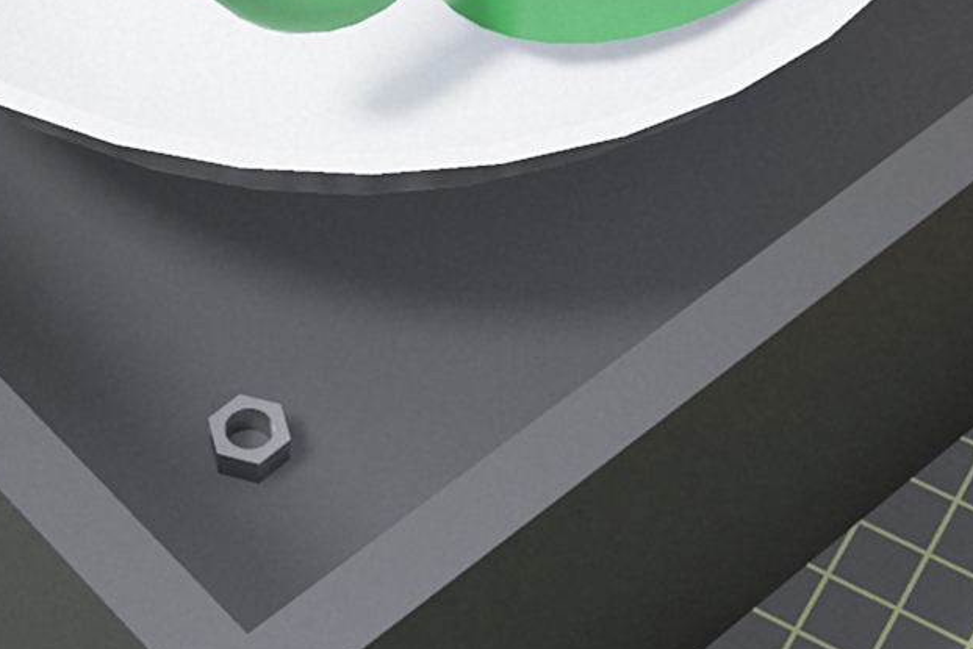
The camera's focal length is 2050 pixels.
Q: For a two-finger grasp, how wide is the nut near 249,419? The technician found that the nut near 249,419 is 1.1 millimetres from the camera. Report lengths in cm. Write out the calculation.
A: 1.1 millimetres can't be right, so I'll go by the picture.
Depth ≈ 26.5 cm
Edge pixels: (211, 449), (287, 428)
Span in the image = sqrt((287 - 211)^2 + (449 - 428)^2) = 79 px
Physical span = depth * span in the image / focal length = 26.5 * 79 / 2050 = 1.0 cm
